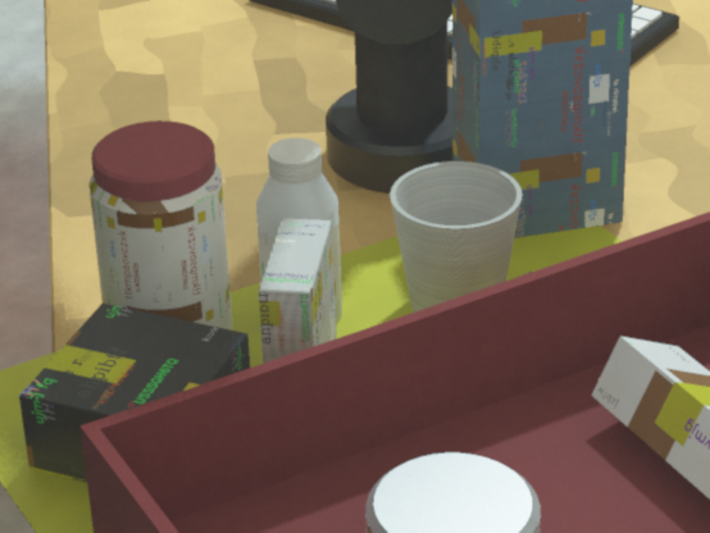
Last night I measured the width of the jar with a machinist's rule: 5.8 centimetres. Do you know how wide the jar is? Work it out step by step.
Actual size ≈ 5.8 cm (your figure)
No estimate is needed, so the answer is 5.8 cm.
